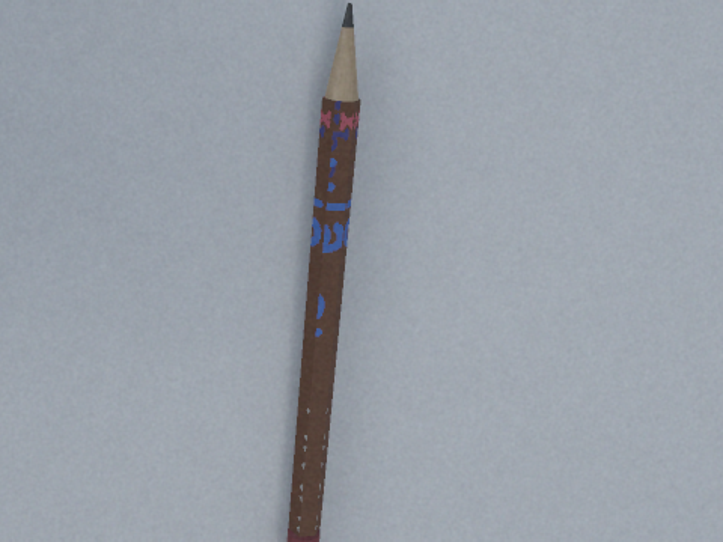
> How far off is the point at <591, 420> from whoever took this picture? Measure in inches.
8.8 inches
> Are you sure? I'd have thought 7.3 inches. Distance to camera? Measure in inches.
8.8 inches
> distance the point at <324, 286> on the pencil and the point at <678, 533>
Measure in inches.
5.3 inches
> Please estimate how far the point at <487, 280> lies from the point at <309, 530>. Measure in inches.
2.9 inches
